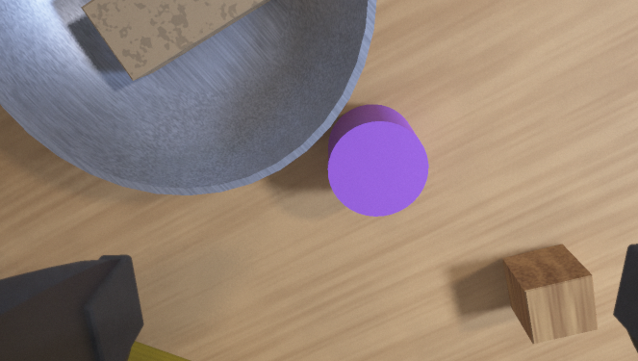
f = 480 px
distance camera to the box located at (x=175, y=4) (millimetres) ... 177
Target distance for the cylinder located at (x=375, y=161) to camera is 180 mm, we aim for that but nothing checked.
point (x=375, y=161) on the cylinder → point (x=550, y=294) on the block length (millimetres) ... 104
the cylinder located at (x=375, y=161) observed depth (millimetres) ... 193
